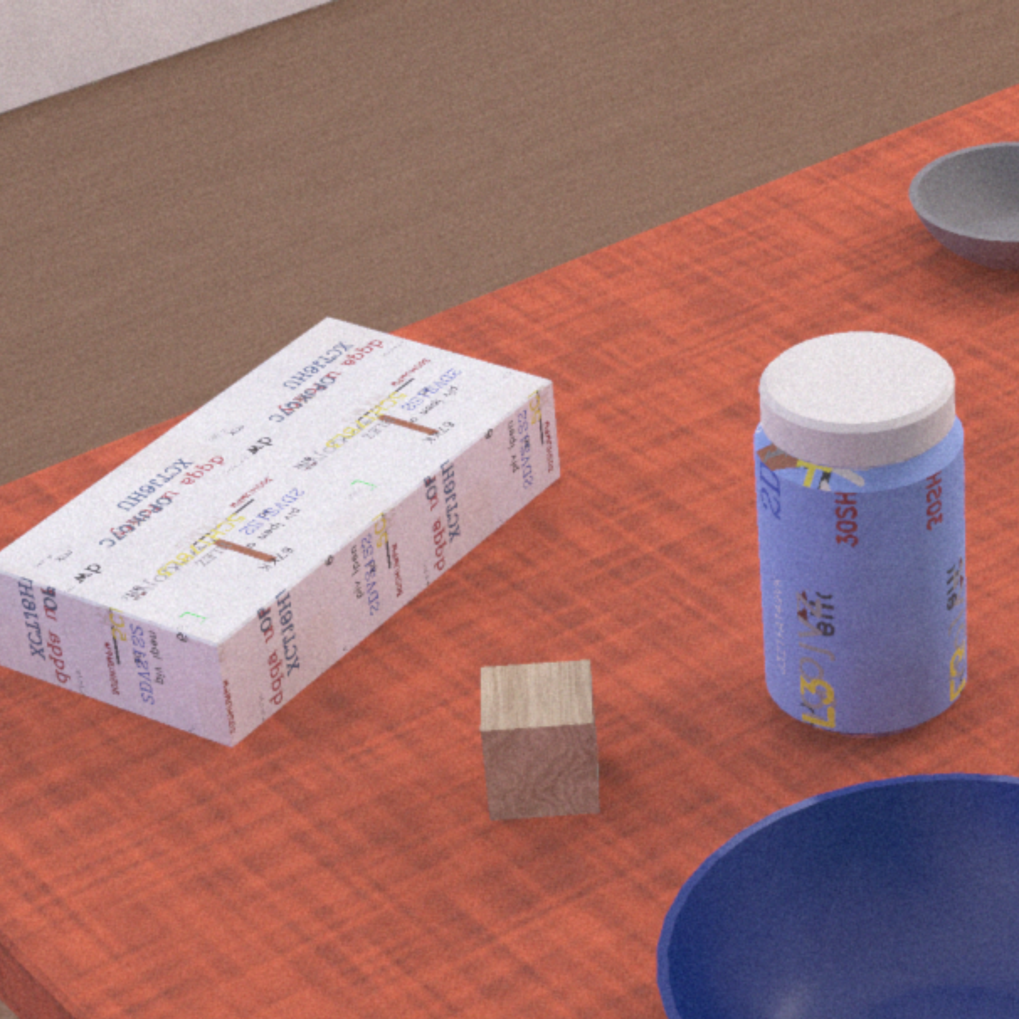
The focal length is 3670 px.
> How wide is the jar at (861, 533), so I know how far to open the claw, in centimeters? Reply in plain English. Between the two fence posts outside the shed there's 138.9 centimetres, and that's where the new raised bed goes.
The true width of the jar at (861, 533) is 5.9 centimetres.
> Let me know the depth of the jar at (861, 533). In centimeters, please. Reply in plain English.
The camera is separated from the jar at (861, 533) by 104 centimetres.
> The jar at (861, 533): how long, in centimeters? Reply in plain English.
The longest visible dimension of the jar at (861, 533) is 11.8 centimetres.
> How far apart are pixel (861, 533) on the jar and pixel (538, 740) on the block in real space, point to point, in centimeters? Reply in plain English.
Between pixel (861, 533) on the jar and pixel (538, 740) on the block, the distance is 10.9 centimetres.
